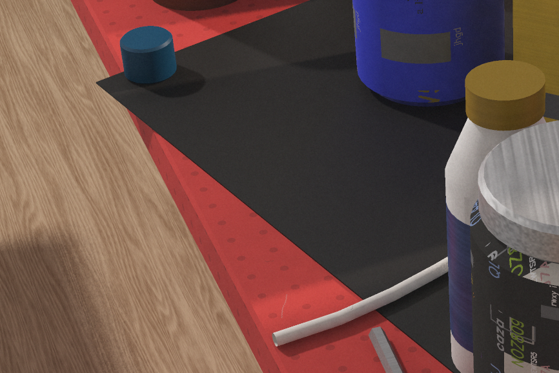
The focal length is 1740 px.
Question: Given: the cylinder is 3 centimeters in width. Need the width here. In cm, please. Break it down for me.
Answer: True span ~ 3.0 cm, as given
Answer: 3.0 cm
